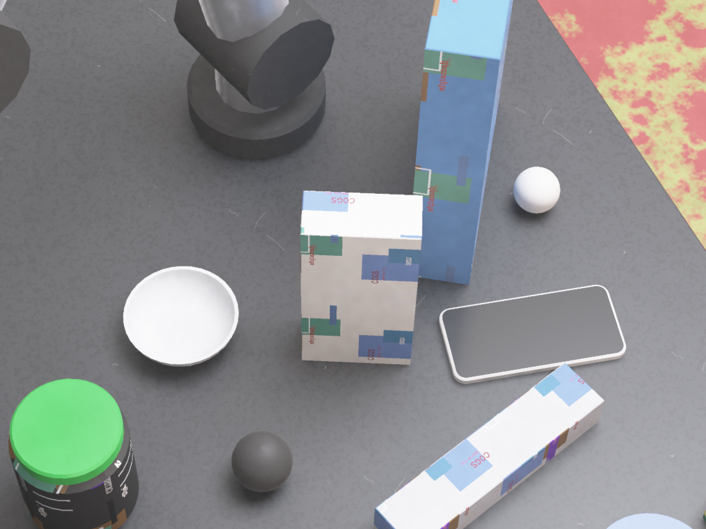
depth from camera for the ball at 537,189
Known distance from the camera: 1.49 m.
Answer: 1.49 m
